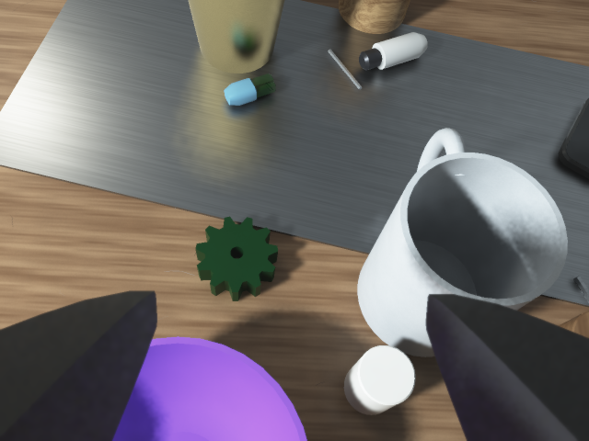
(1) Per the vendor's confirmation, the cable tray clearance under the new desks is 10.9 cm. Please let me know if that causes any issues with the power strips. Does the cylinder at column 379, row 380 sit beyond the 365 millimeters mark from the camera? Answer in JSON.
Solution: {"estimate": false}
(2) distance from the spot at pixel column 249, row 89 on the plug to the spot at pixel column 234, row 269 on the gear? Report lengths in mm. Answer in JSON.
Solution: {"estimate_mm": 132}
